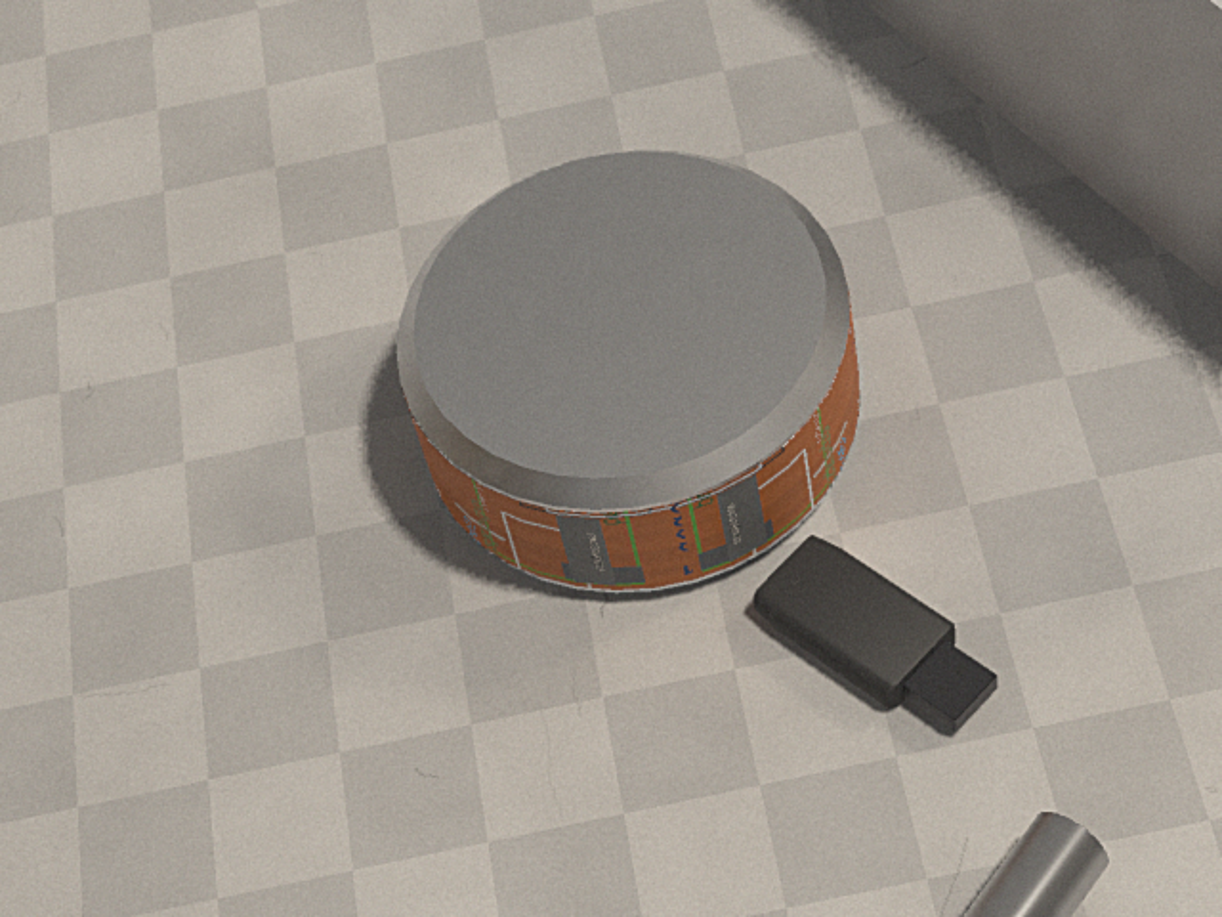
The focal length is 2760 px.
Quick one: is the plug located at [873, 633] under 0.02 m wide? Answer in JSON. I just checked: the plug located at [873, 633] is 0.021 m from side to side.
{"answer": false}
